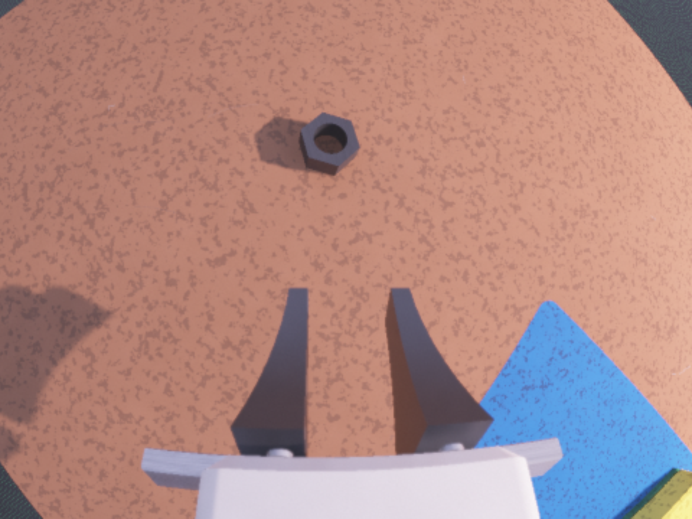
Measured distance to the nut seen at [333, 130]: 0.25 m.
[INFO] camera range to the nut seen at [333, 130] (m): 0.25
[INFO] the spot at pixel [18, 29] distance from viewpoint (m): 0.23
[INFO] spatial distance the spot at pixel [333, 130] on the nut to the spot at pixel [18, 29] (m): 0.266
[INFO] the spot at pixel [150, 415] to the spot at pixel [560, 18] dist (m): 0.452
